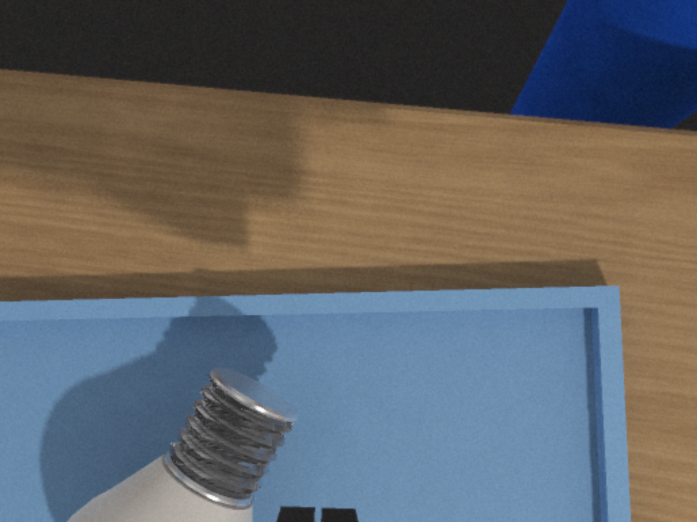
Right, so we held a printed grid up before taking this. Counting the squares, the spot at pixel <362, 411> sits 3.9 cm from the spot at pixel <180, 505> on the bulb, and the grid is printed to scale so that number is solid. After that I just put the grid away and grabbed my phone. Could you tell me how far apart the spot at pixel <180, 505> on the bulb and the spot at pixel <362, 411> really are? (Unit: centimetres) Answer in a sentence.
It's 3.9 cm.
